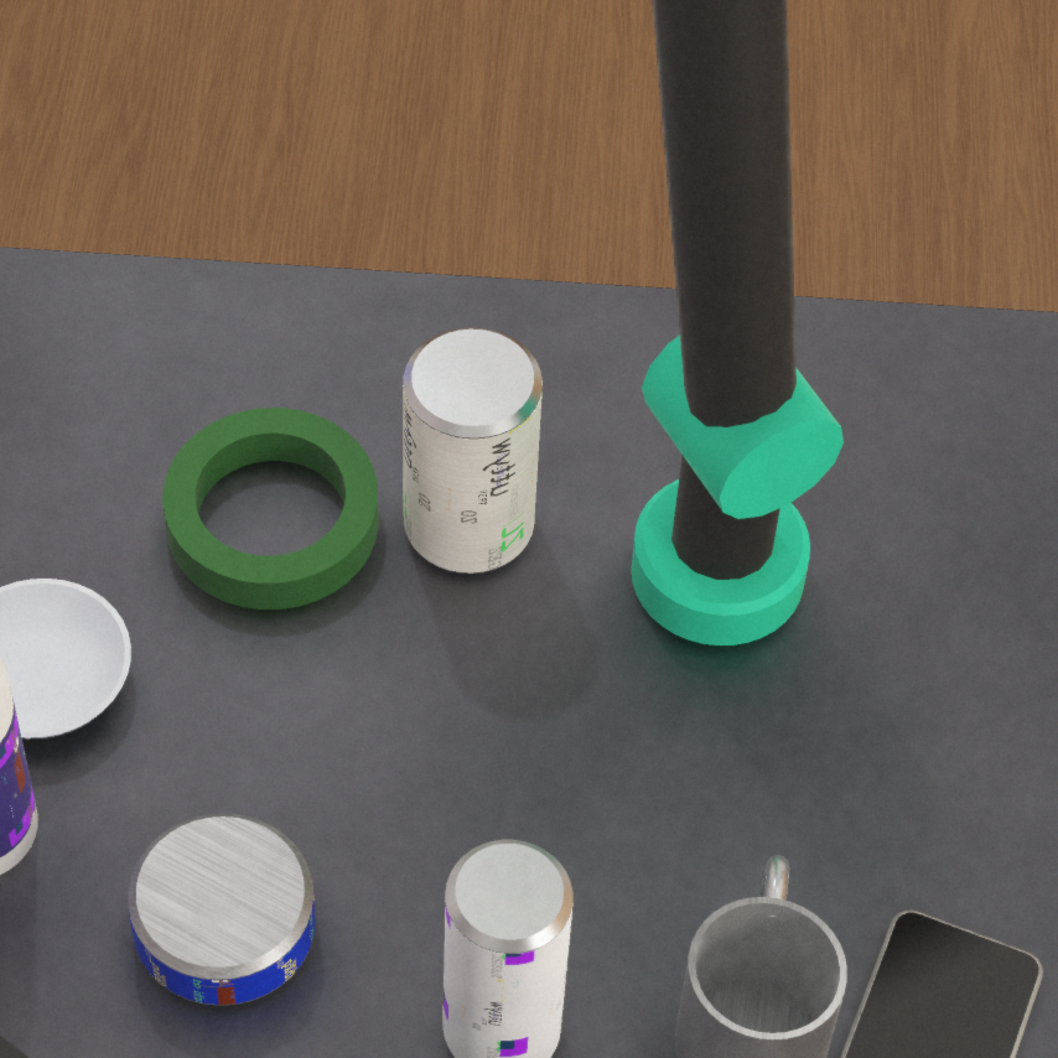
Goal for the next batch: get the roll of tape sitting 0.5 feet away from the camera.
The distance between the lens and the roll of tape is 4.7 feet.
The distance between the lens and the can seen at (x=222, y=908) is 4.3 feet.
